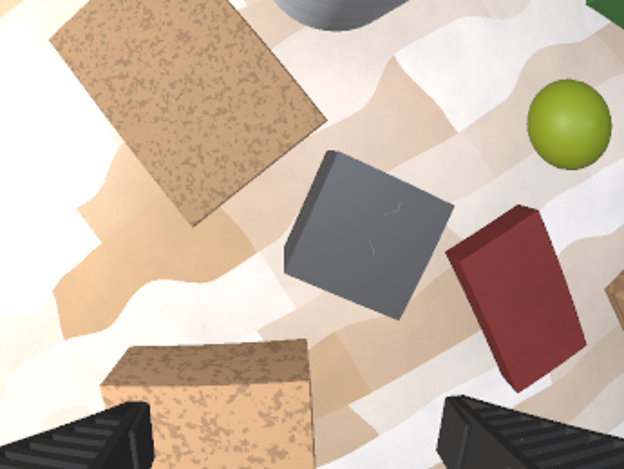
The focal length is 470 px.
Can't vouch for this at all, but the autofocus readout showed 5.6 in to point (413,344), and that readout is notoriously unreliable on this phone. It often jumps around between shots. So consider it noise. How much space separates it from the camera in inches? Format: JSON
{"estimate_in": 8.6}
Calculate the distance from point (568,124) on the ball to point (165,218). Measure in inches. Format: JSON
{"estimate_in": 6.9}
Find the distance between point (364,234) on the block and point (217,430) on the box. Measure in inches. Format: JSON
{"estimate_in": 3.8}
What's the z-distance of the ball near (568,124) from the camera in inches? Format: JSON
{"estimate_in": 6.6}
